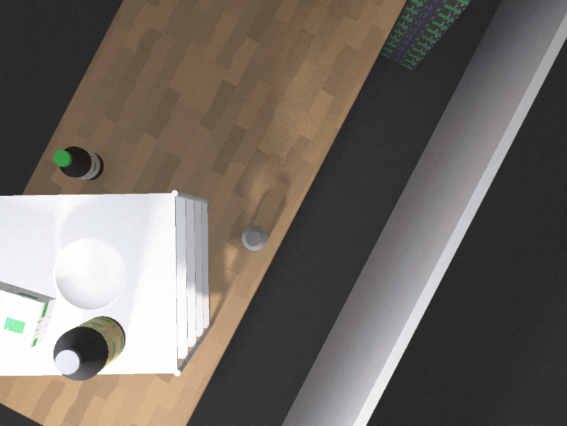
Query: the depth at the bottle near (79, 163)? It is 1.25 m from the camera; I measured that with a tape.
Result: 1.25 m
